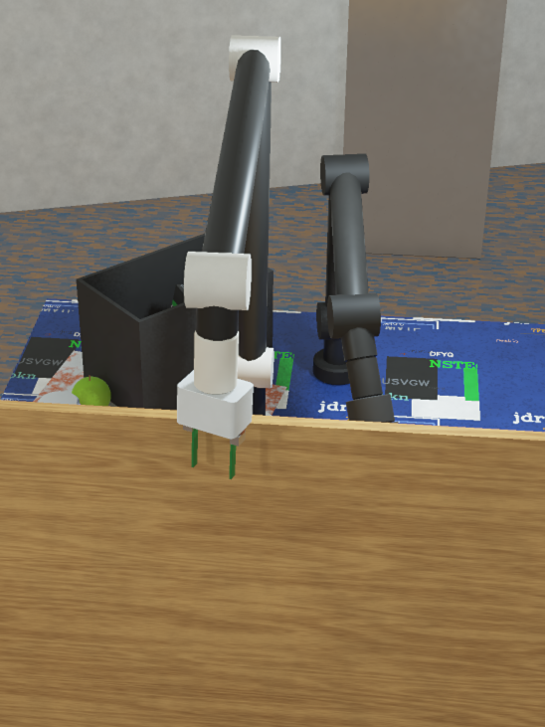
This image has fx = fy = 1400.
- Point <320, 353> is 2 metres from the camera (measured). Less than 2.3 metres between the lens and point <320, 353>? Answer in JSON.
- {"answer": true}
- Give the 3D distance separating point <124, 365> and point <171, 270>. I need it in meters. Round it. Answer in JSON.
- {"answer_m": 0.2}
